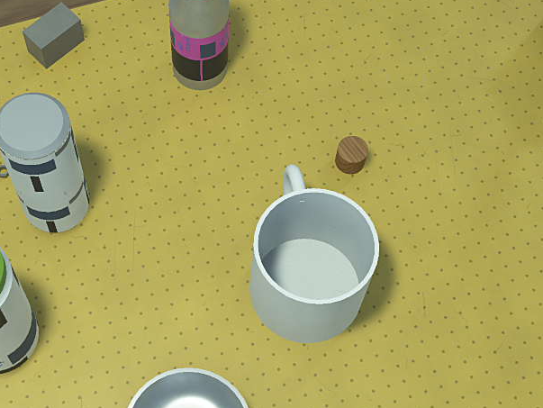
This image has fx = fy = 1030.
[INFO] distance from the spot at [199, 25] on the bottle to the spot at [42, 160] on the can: 17 centimetres
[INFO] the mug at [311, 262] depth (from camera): 81 centimetres
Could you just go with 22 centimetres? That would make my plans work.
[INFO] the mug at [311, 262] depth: 81 centimetres
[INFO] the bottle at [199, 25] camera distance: 80 centimetres
